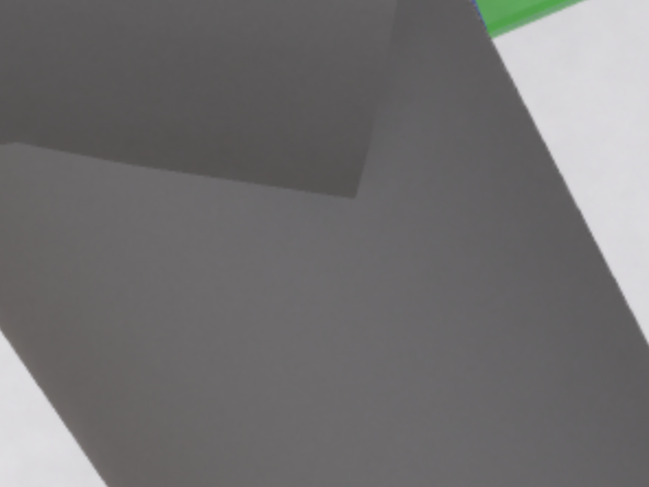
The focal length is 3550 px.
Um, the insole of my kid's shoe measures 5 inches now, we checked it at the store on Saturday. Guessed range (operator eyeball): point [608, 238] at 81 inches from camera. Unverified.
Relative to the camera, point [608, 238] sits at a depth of 70 inches.
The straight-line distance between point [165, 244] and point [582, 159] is 52 inches.
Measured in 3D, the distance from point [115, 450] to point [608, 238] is 51 inches.
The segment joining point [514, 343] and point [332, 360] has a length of 1 inch.
